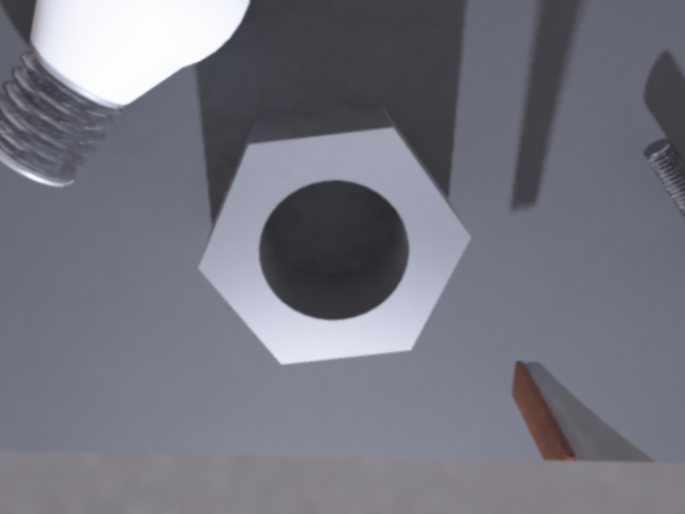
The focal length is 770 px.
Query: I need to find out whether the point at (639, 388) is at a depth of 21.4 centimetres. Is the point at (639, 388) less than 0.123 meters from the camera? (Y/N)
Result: N
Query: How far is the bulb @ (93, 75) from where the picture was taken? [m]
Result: Approximately 0.109 meters
